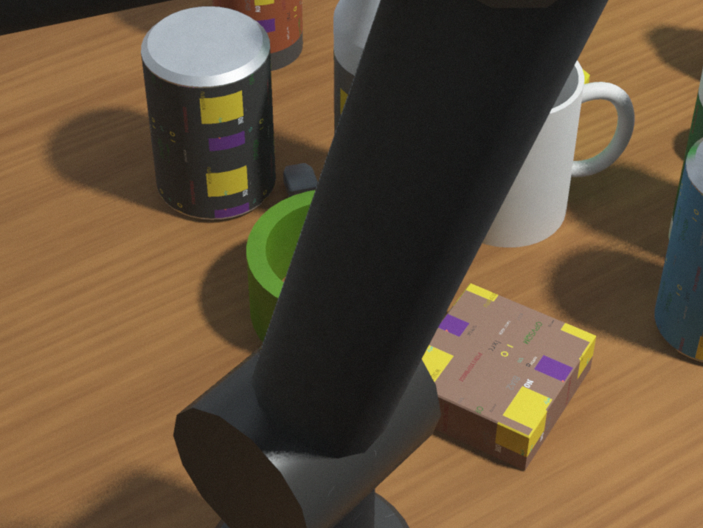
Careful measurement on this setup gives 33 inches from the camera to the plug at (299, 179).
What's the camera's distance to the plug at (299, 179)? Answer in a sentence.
I'll go with the given 33 inches.
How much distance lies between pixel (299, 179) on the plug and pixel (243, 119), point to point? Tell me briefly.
2.7 inches
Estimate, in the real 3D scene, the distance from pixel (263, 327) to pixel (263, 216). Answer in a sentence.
I get 2.2 inches.
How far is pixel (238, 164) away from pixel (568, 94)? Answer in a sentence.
I get 6.9 inches.
